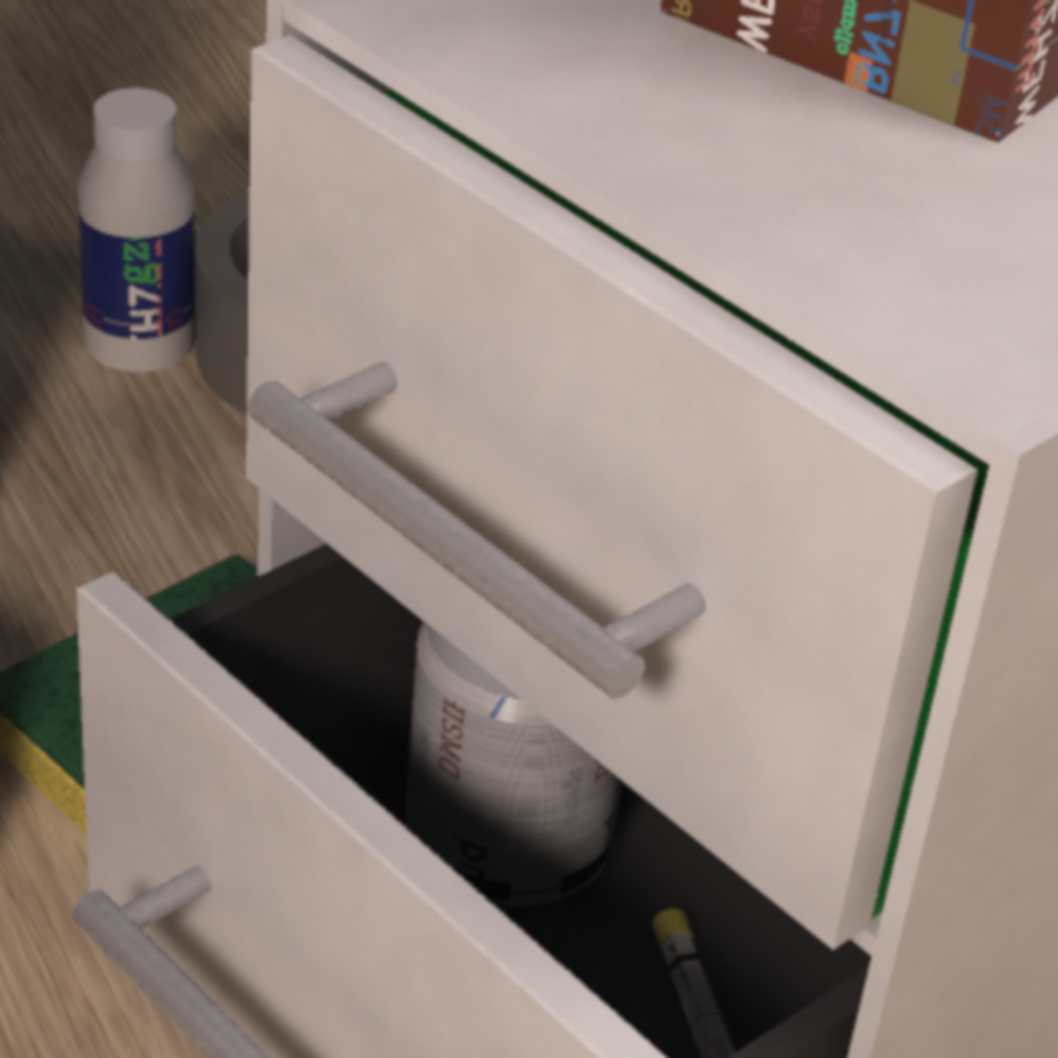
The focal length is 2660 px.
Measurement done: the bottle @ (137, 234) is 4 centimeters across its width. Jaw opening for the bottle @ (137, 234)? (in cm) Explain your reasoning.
Real size = 4.0 cm, as given
Answer: 4.0 cm
